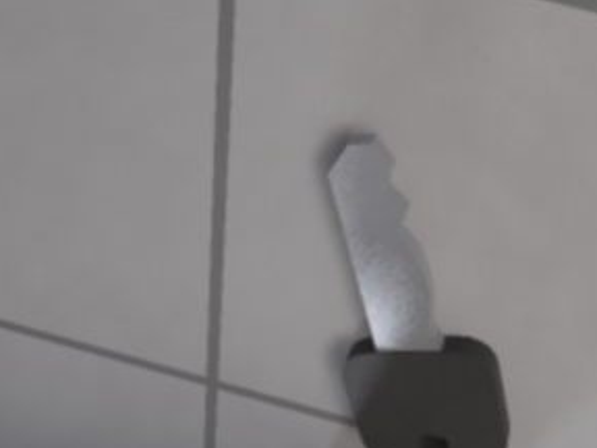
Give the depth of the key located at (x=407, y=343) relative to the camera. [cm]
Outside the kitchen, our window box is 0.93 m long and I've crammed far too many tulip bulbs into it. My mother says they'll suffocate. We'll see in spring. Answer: approximately 10.4 cm
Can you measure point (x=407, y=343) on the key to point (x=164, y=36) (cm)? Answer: approximately 4.1 cm
